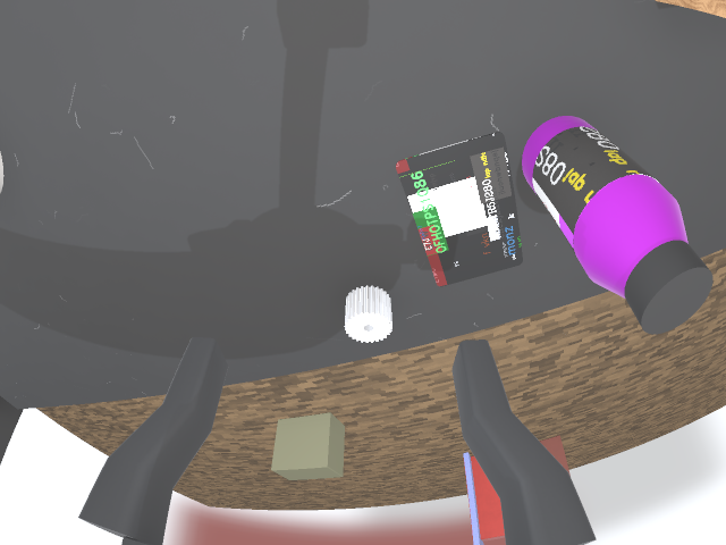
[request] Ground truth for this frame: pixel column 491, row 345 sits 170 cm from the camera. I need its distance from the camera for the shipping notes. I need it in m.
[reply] It's 1.7 metres away.
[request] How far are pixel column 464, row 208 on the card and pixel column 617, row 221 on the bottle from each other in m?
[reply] I get 0.091 metres.
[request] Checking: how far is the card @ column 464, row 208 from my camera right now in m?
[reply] That's 0.185 metres.
